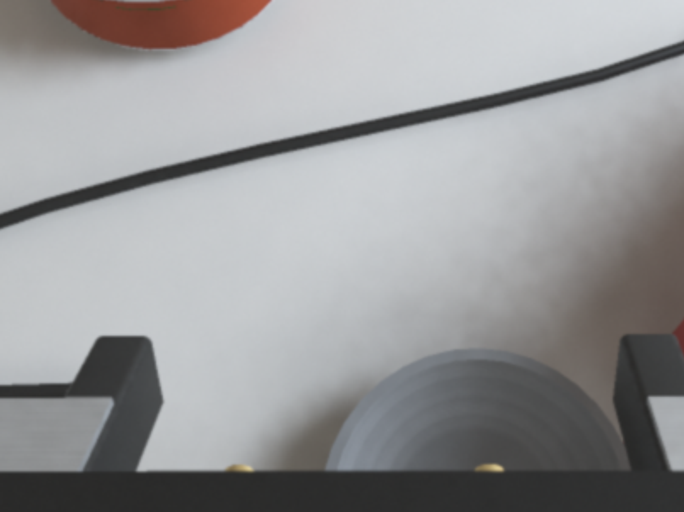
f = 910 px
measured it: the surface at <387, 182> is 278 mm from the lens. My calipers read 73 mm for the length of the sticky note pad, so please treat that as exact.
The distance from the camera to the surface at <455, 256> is 270 mm.
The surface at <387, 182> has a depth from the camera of 278 mm.
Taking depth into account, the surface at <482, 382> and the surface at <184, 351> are 85 mm apart.
